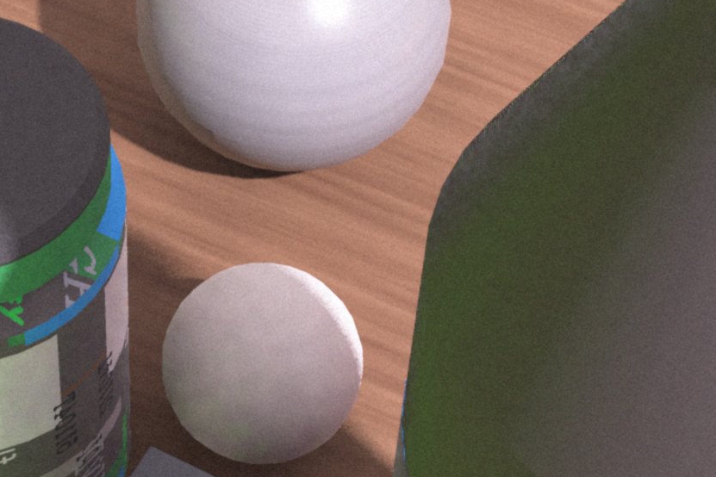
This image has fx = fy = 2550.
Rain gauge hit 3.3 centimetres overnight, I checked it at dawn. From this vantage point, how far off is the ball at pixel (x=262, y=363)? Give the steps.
Actual size ≈ 3.9 cm
Edges: (162, 363), (362, 363)
Apparent size = 362 - 162 = 200 px
Distance = focal length · actual size / apparent size = 2550 · 3.9 / 200 = 49.7 cm
